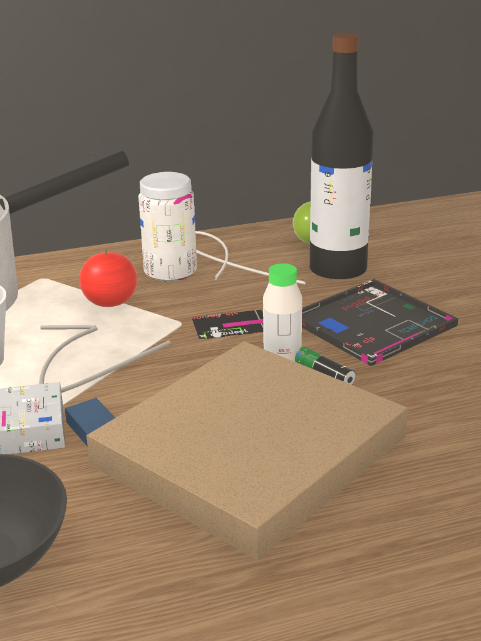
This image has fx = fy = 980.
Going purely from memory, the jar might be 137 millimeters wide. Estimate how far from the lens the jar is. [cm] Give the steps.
Actual size ≈ 6.8 cm
Opposite edges: (141, 228), (195, 225)
Size in pixels = √((195 − 141)² + (228 − 225)²) = 54 px
Distance = focal length × actual size / size in pixels = 980 × 6.8 / 54 = 123.4 cm
